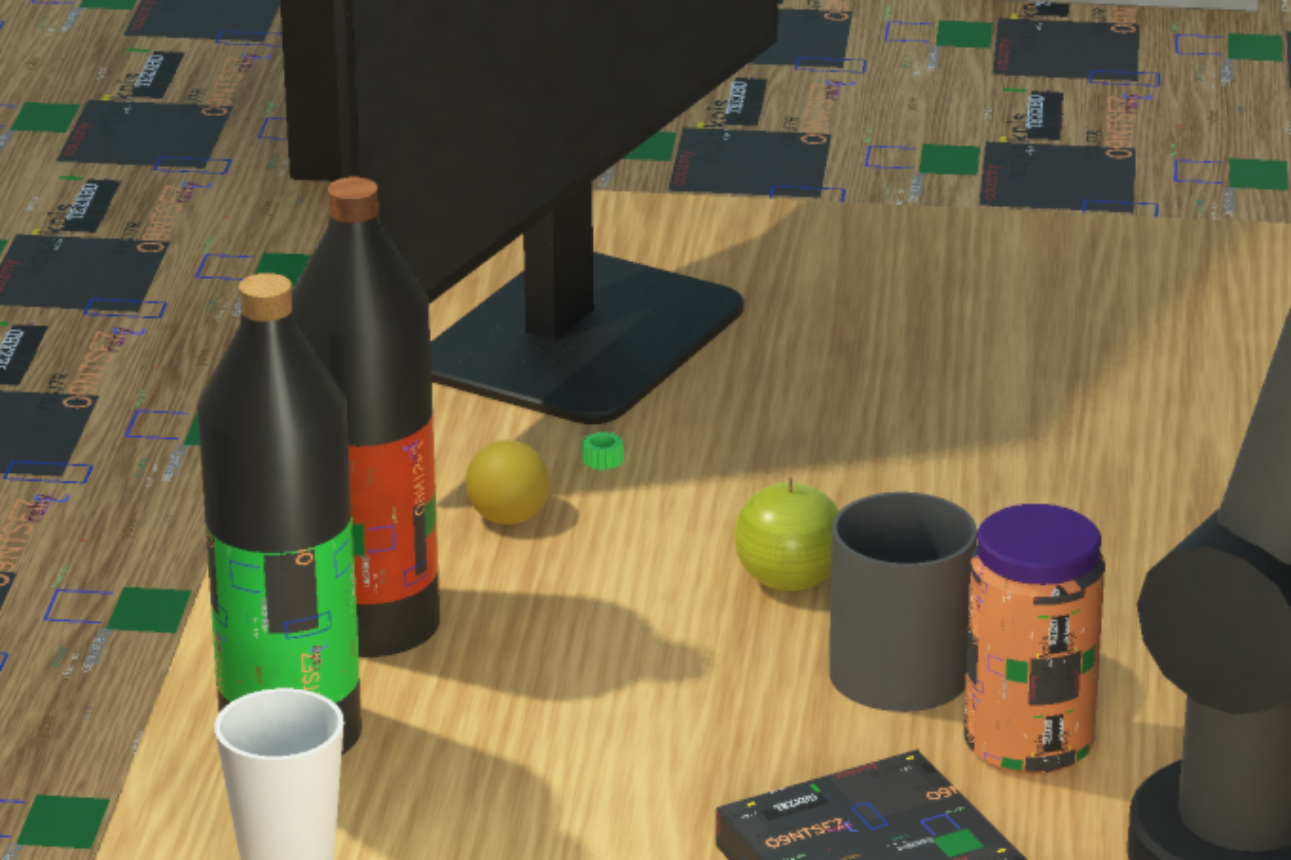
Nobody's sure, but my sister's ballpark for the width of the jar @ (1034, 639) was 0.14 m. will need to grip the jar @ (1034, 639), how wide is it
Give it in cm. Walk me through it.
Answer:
Depth ≈ 252.3 cm
Opposite edges: (969, 636), (1098, 642)
Span in the image = √((1098 − 969)² + (642 − 636)²) = 129 px
Focal length ≈ 4180 px
Actual span = depth × span in the image ÷ focal length = 252.3 × 129 ÷ 4180 = 7.8 cm
